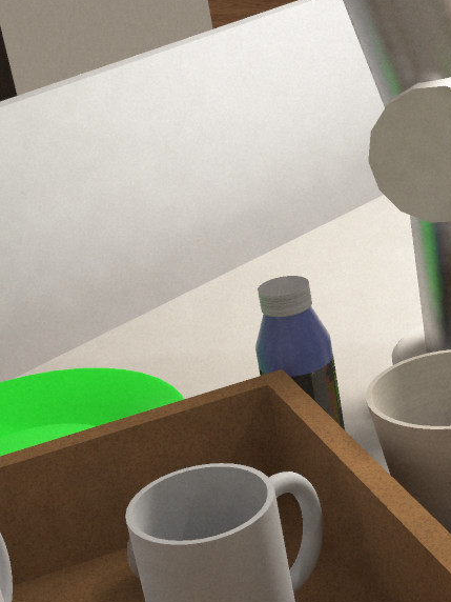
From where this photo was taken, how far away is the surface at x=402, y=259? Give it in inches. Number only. 42.1
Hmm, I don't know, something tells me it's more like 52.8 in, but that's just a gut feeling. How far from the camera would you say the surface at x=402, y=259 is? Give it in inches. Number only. 42.1
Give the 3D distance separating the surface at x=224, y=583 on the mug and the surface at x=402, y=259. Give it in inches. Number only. 22.2
